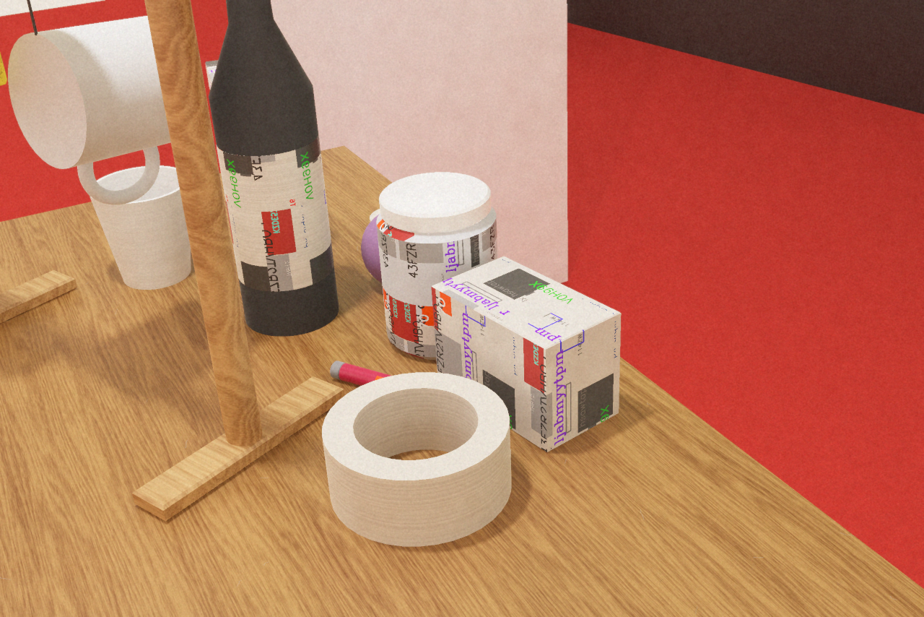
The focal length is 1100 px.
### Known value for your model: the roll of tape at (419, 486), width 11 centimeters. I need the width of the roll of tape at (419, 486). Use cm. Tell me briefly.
I'll go with the given 11 centimeters.

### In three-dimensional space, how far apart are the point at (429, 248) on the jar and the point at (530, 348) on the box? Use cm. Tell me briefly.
12.7 centimeters

